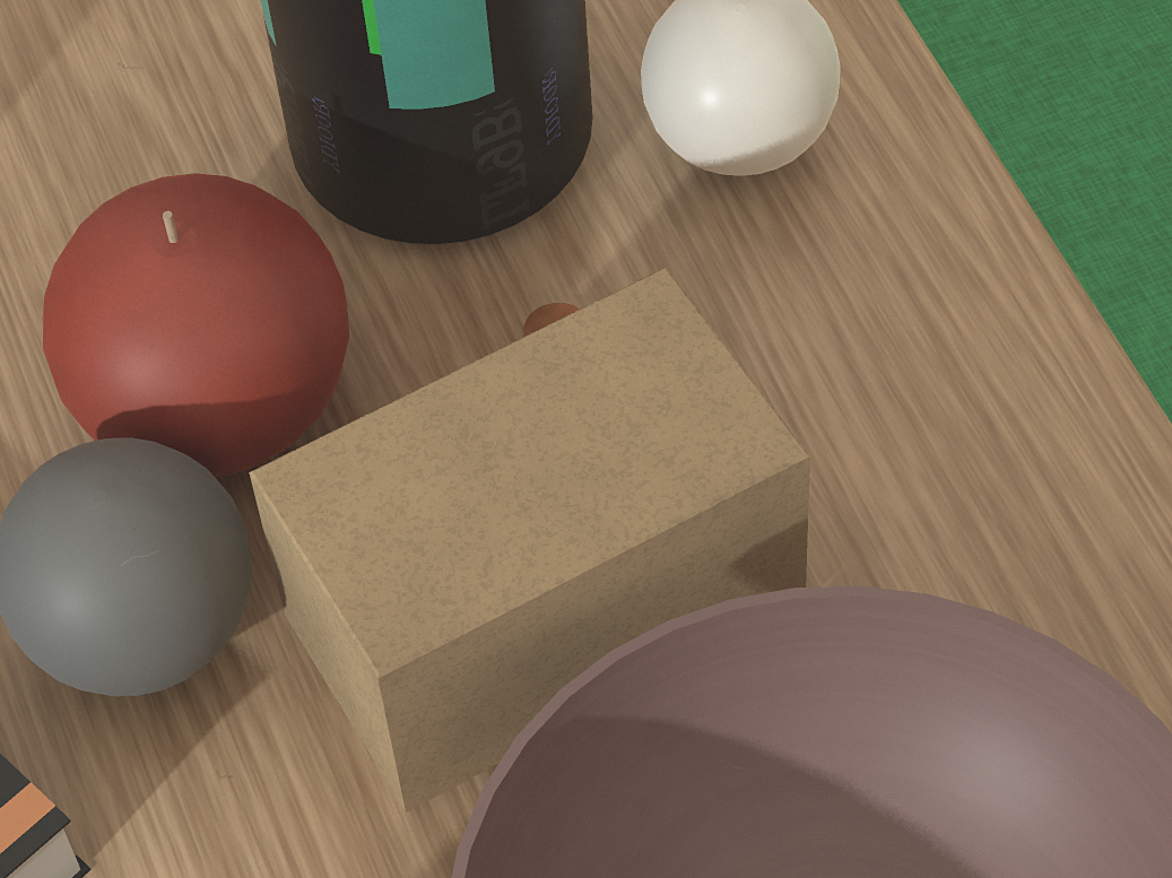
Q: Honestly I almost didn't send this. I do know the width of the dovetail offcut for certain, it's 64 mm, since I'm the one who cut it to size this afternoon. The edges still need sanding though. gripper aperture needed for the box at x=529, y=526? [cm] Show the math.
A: Depth ≈ 74.5 cm
Opposite edges: (453, 372), (613, 649)
Span in the image = √((613 - 453)² + (649 - 372)²) = 320 px
Focal length ≈ 2970 px
Actual span = depth × span in the image / focal length = 74.5 × 320 / 2970 = 8.0 cm
